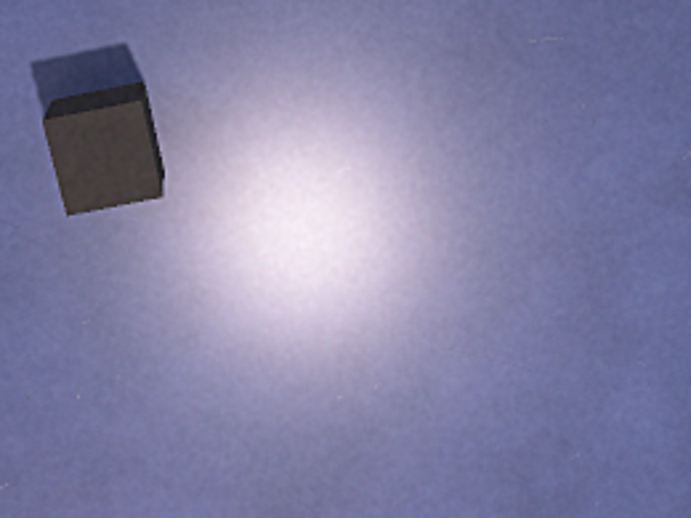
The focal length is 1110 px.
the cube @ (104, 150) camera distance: 34 cm
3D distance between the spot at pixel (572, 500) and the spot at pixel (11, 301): 23 cm
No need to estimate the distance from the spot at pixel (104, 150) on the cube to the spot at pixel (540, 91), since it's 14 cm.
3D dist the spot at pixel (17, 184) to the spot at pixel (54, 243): 2 cm
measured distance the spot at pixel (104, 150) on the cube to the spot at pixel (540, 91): 14 cm
